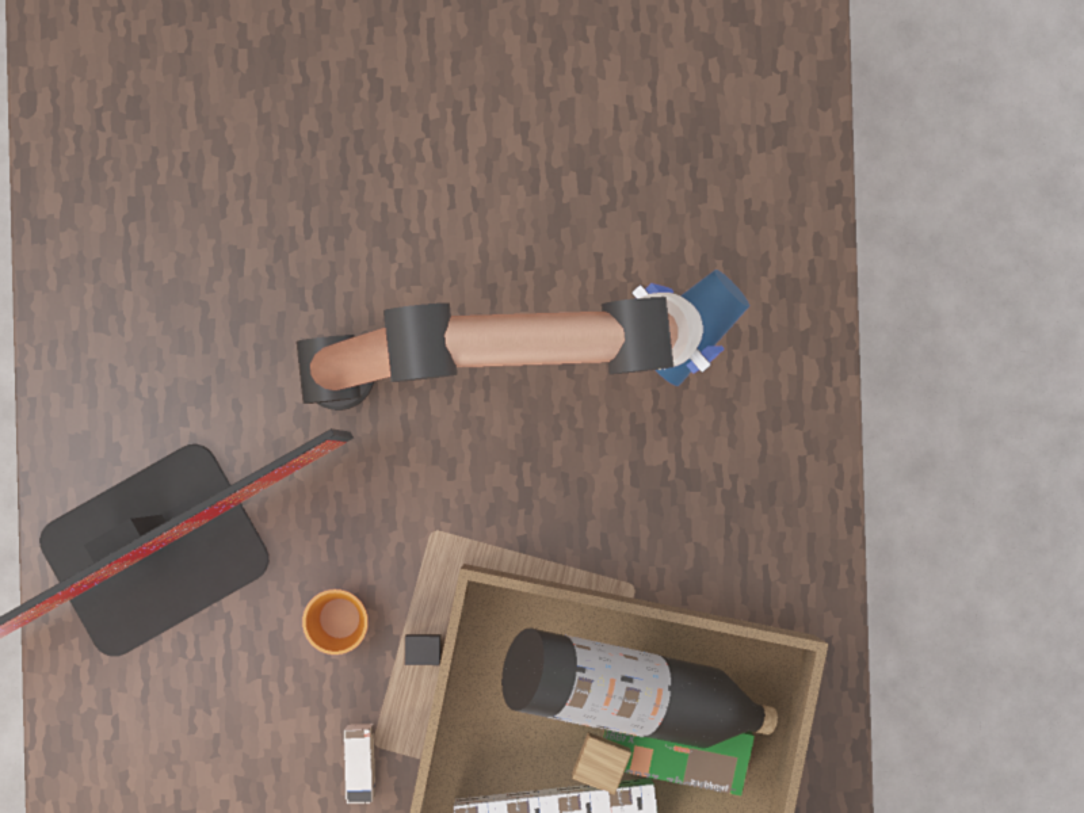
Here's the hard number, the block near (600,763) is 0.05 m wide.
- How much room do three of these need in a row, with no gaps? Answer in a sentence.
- That would be 0.15 m.
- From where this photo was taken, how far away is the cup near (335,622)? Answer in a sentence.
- That's 3.52 m.
